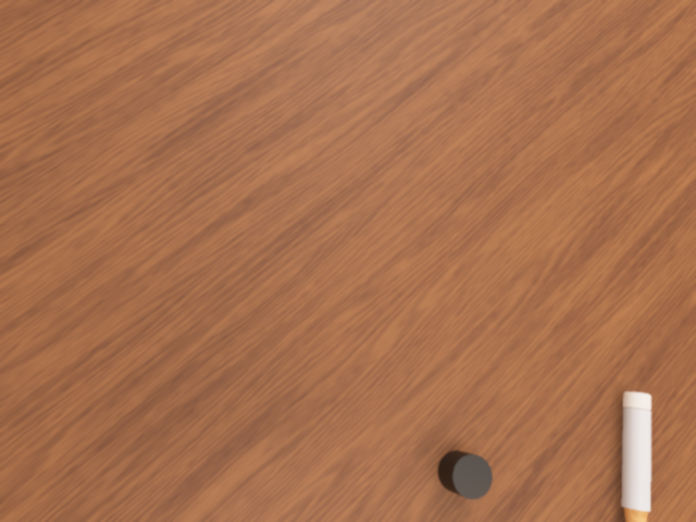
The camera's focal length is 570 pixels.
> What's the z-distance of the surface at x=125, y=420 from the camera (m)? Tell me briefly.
It's 0.32 metres away.
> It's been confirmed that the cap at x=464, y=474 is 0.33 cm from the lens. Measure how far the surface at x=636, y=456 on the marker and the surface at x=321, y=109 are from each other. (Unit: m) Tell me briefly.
Just about 0.309 metres.
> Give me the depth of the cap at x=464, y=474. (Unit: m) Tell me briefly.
I think there's been a mix-up: it looks like 0.333 metres, not 0.33 cm.
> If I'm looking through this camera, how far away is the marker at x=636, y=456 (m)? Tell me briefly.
Approximately 0.371 metres.
